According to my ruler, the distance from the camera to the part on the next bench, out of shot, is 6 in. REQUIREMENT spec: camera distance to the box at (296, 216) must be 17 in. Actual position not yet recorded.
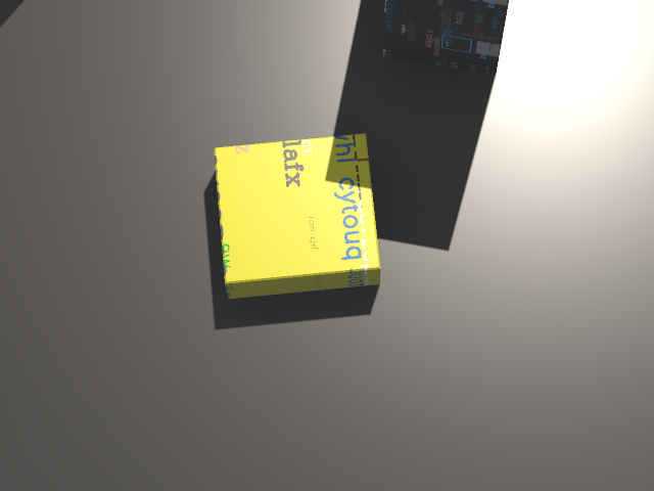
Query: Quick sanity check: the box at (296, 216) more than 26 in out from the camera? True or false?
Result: True.
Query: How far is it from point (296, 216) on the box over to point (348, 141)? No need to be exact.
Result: 2 in.
